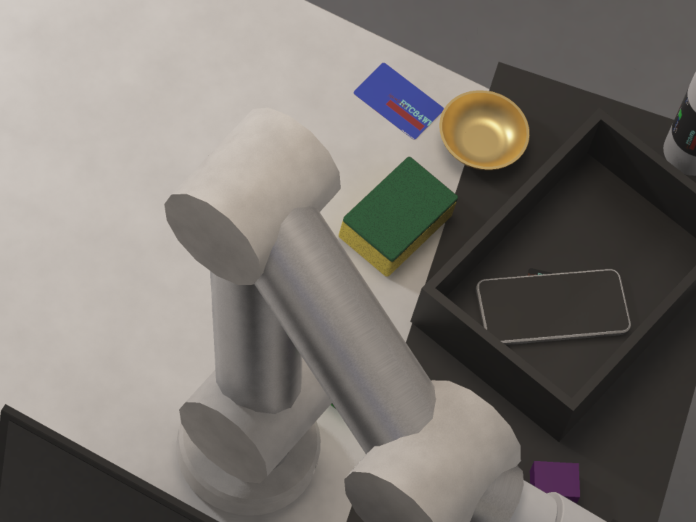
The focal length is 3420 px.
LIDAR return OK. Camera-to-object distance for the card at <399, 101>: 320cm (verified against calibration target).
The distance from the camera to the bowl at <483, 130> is 319cm.
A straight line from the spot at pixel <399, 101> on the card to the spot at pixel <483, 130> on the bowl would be 8cm long.
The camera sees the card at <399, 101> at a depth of 320cm.
